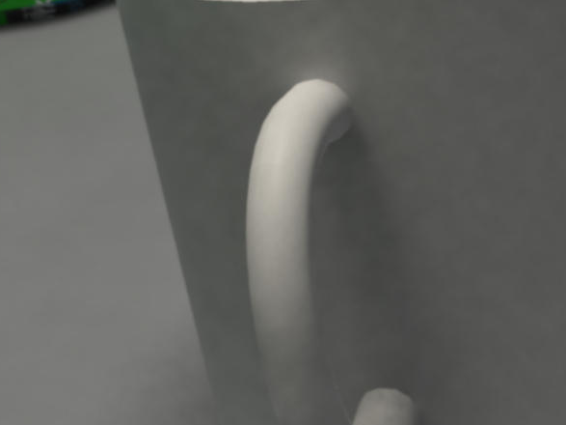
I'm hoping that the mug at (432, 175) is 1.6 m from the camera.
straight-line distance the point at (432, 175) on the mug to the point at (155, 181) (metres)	0.18
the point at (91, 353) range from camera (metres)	0.67
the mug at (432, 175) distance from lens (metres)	0.56
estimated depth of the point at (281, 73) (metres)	0.56
